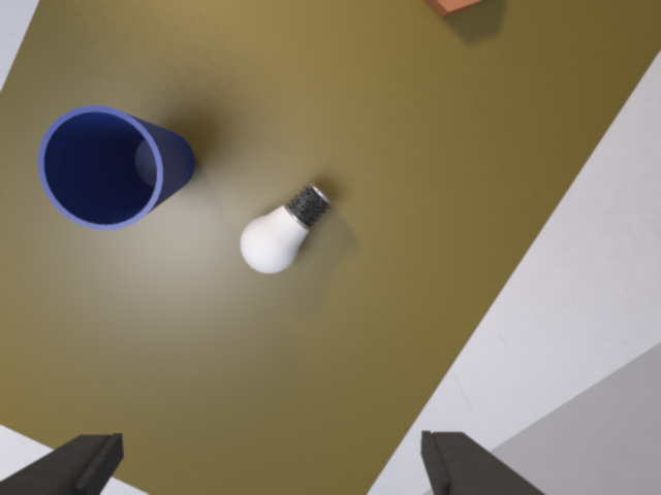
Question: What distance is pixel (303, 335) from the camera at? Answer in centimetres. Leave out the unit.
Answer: 40

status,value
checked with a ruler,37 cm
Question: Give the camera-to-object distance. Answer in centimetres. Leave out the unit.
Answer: 37

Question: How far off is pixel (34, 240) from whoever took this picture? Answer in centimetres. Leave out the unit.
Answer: 35

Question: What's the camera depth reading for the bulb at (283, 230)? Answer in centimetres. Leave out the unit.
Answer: 32

